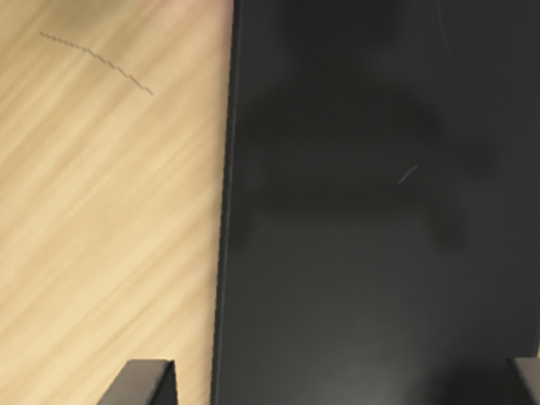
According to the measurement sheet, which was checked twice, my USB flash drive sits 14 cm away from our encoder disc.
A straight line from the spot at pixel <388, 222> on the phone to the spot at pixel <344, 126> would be 2 cm long.
